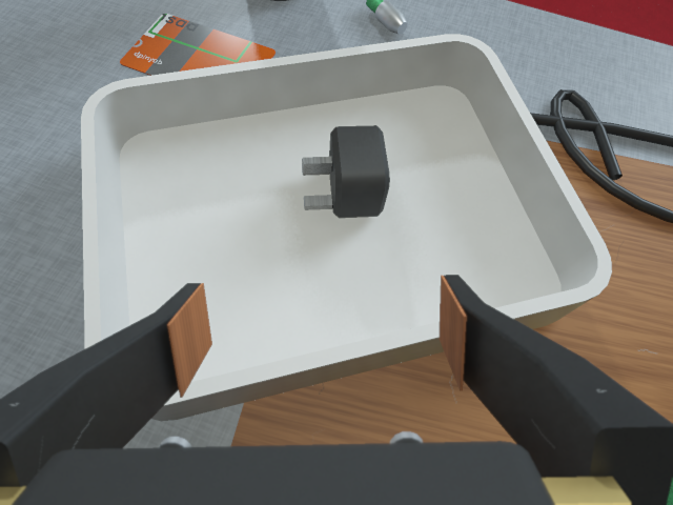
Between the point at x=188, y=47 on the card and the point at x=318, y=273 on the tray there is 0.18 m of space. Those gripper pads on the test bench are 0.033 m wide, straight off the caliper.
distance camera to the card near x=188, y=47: 0.292 m
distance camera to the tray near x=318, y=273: 0.224 m
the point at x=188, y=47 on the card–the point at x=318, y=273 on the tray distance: 0.18 m
